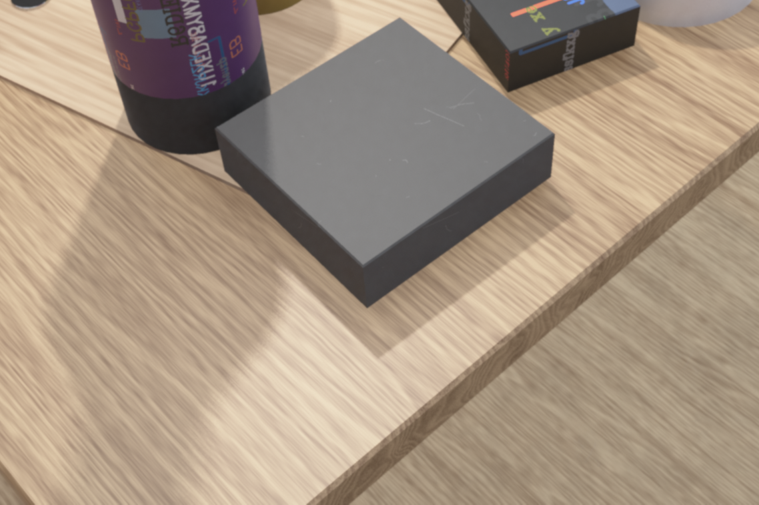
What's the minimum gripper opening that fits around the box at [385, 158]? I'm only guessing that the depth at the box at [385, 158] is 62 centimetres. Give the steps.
Distance: about 56.6 cm
Edge pixels: (281, 225), (483, 80)
Apparent size = sqrt((483 - 281)^2 + (225 - 80)^2) = 249 px
Focal length: about 1190 px
Actual size = distance * apparent size / focal length = 56.6 * 249 / 1190 = 11.8 cm
